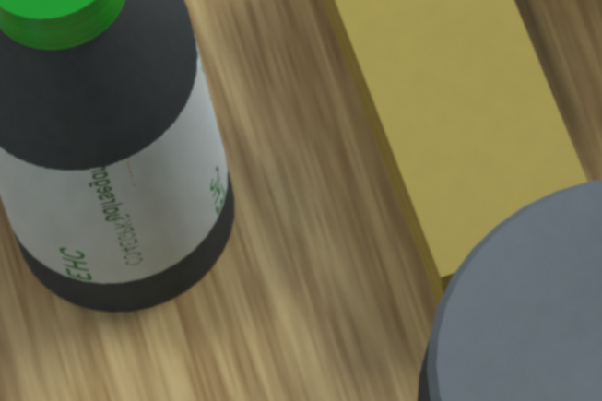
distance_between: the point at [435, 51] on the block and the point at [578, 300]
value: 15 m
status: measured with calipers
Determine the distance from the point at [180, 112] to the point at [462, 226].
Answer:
7 cm
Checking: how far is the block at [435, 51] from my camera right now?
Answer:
101.2 cm
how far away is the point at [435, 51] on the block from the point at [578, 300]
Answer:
It looks closer to 14.7 cm, so I'd double-check that 15 m.
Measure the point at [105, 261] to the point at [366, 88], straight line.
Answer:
7.1 cm
